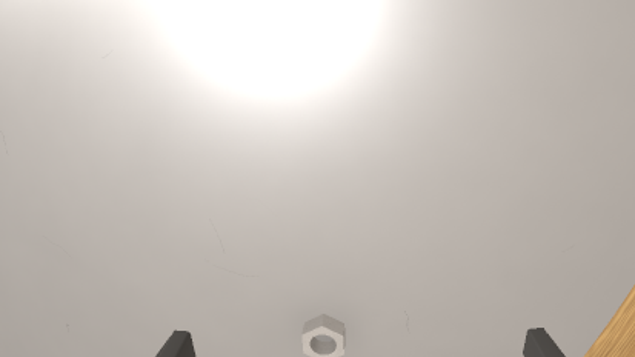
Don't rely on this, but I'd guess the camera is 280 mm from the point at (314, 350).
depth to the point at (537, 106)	222 mm
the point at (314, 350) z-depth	271 mm
